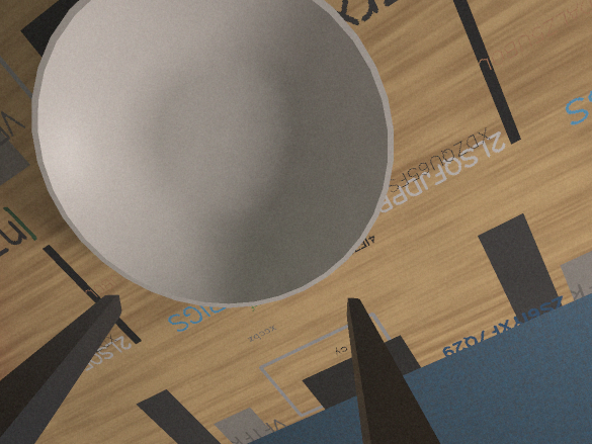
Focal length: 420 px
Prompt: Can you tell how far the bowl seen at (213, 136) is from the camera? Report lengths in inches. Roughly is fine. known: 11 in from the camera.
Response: 11 in.

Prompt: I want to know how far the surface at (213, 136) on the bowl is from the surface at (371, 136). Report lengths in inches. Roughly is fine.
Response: 4 in.

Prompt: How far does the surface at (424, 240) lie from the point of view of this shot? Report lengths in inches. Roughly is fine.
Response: 12 in.

